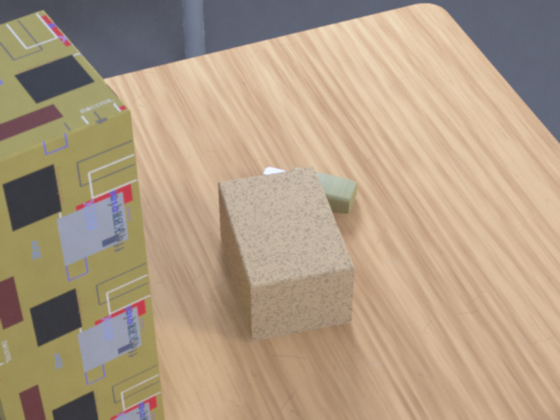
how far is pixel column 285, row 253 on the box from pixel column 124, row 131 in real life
Roughly 17.4 centimetres
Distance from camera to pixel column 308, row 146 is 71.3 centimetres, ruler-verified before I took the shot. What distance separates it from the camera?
71.3 centimetres
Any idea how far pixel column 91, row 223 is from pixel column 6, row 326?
Roughly 5.2 centimetres
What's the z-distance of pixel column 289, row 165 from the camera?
Roughly 70.1 centimetres
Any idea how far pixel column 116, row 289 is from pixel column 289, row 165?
Roughly 23.4 centimetres
